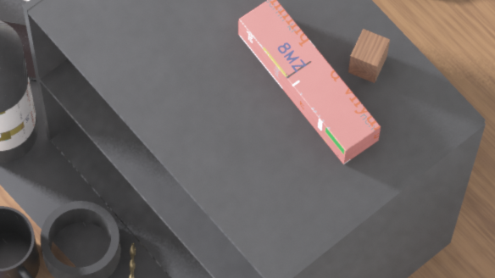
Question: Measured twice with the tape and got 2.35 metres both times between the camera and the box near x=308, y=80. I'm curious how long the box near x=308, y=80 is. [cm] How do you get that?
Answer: Depth ≈ 235.0 cm (given)
Edge pixels: (252, 10), (365, 149)
Size in the image = √((365 - 252)² + (149 - 10)²) = 179 px
Focal length ≈ 2210 px
True size = depth × size in the image / focal length = 235.0 × 179 / 2210 = 19.0 cm
